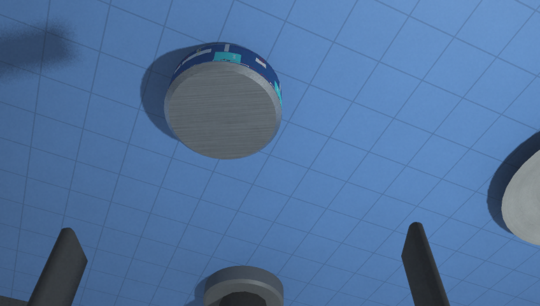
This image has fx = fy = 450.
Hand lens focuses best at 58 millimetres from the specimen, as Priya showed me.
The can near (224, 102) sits 313 millimetres from the camera.
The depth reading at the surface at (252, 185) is 411 millimetres.
